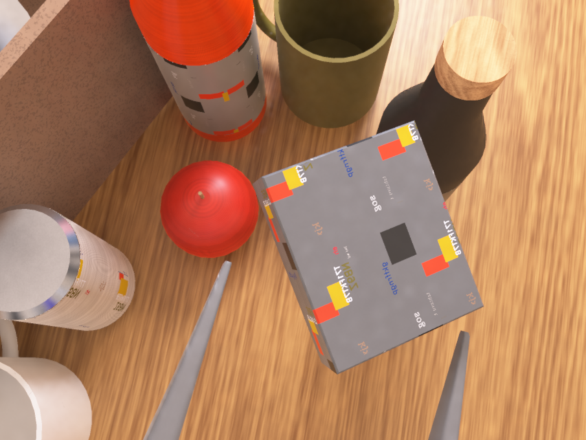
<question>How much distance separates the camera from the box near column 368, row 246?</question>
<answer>That's 23.7cm.</answer>
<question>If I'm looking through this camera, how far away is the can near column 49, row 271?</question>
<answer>It's 33.6cm away.</answer>
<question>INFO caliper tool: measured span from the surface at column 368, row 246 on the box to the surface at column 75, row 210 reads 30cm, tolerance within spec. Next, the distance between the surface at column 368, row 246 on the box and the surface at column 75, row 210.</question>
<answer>It comes to 30cm.</answer>
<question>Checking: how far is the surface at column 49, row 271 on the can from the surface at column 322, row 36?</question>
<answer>Straight line: 28.7cm.</answer>
